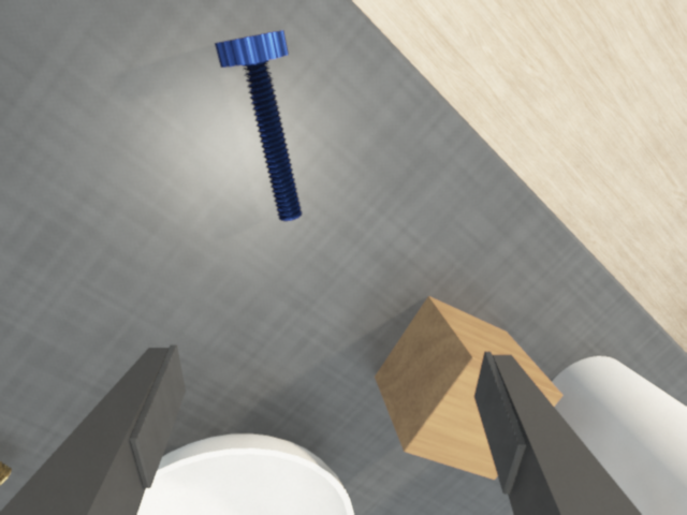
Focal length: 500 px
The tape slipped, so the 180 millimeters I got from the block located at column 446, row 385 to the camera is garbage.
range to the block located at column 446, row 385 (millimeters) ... 203
